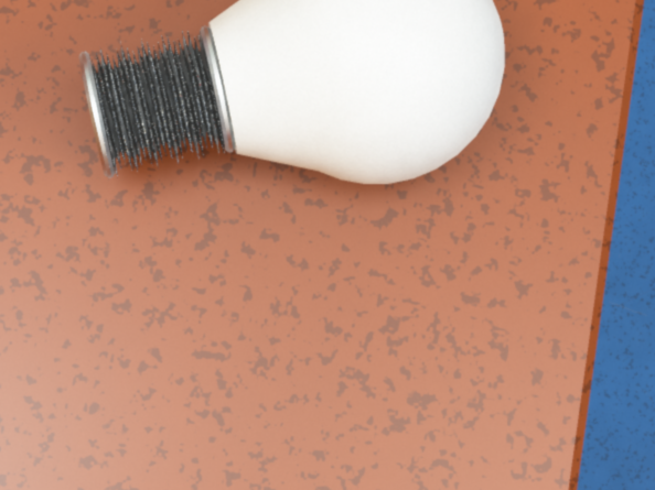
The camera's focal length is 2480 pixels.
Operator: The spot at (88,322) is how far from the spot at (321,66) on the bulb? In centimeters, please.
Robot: 7.8
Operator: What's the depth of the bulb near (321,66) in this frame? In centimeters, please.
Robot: 46.2
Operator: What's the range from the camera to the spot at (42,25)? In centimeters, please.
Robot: 50.8
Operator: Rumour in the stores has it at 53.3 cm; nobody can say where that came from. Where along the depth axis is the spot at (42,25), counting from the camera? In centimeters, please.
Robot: 50.8
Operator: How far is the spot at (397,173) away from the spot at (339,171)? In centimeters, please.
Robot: 1.1
